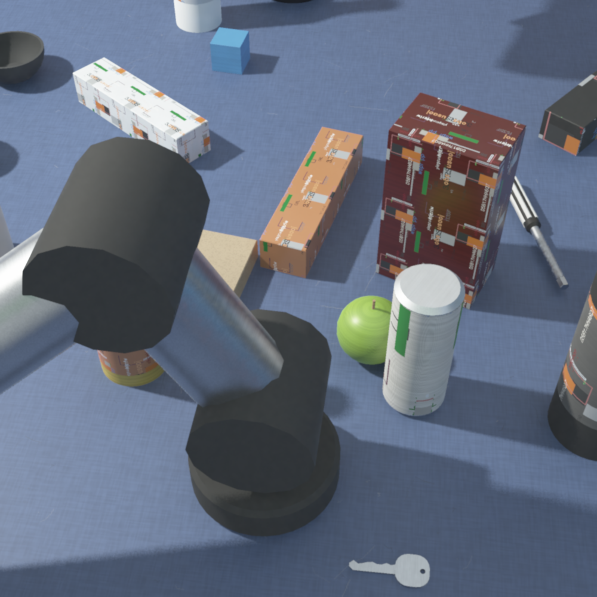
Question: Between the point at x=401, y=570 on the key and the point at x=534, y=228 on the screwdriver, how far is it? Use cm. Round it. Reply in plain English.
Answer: The distance from the point at x=534, y=228 on the screwdriver to the point at x=401, y=570 on the key is 39cm.

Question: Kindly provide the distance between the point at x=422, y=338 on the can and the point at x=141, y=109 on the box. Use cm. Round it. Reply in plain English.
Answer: As the crow flies, the point at x=422, y=338 on the can to the point at x=141, y=109 on the box is 47cm.

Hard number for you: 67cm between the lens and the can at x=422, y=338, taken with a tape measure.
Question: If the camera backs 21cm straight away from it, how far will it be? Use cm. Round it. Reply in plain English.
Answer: It works out to 88cm.

